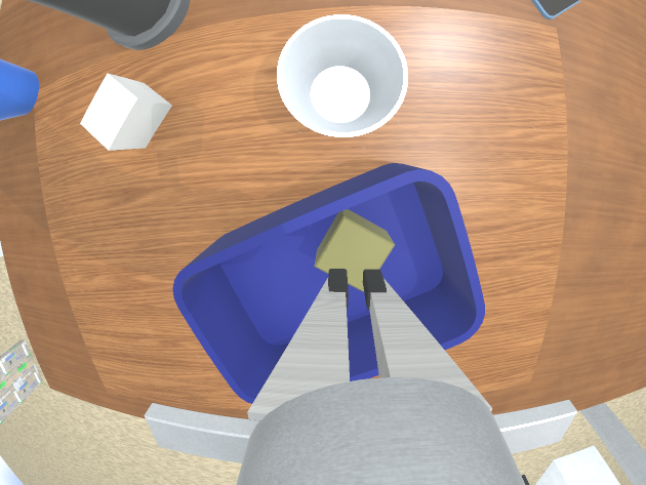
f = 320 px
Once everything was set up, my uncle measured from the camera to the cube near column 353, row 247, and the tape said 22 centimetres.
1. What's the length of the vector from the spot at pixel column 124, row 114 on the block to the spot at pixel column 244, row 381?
21.6 centimetres
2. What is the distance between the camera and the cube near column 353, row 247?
22 centimetres
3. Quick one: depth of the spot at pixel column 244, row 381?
22.8 centimetres
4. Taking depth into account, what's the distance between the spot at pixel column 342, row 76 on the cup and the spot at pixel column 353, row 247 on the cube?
12.9 centimetres
